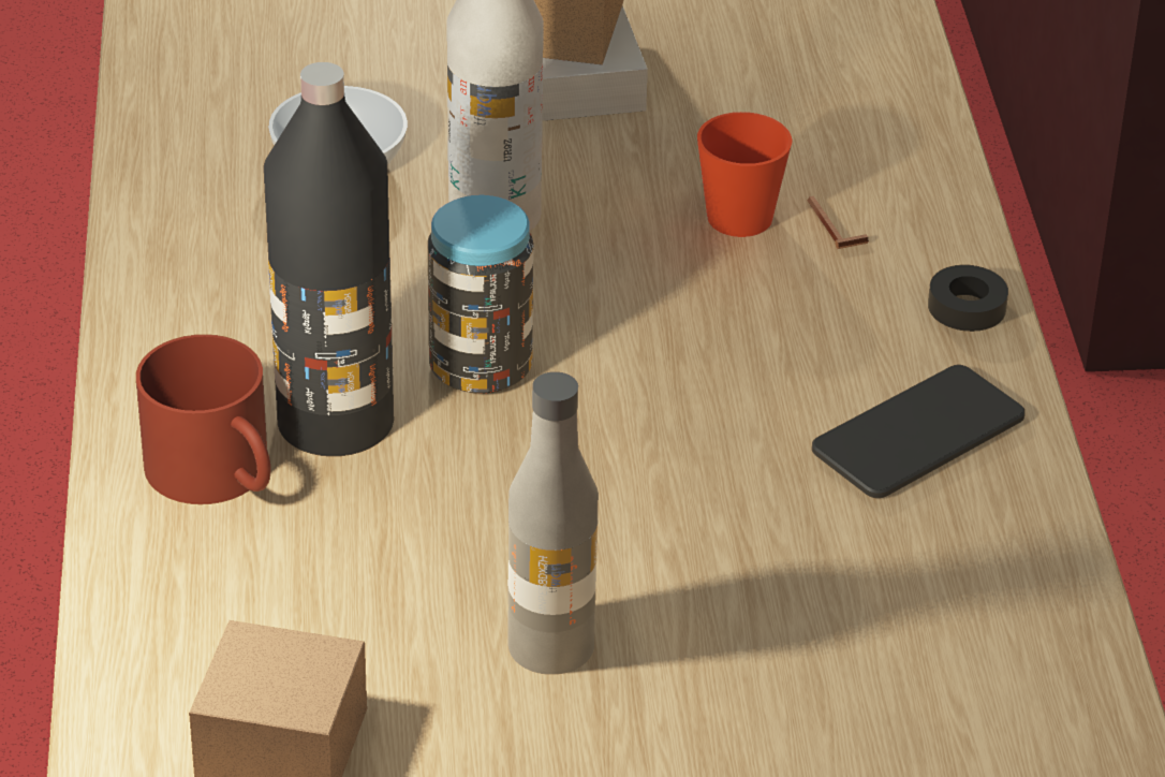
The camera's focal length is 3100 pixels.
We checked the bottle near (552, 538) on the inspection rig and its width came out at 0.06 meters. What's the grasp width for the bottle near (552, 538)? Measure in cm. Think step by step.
Actual size = 6.0 cm (your figure)
There's nothing to calculate: the width is 6.0 cm.
